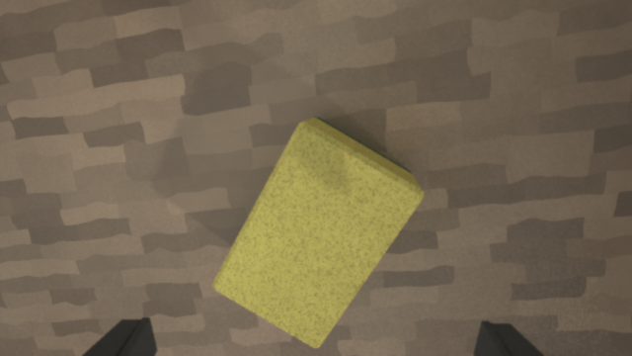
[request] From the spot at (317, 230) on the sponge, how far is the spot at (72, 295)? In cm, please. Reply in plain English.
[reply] Between the spot at (317, 230) on the sponge and the spot at (72, 295), the distance is 17.7 cm.
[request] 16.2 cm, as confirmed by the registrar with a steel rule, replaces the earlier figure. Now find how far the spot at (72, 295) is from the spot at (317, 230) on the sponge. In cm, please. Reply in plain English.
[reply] Taking depth into account, the spot at (317, 230) on the sponge and the spot at (72, 295) are 16.2 cm apart.
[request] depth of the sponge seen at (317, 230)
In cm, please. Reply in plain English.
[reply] Along the camera's viewing axis, the sponge seen at (317, 230) is 12.8 cm out.
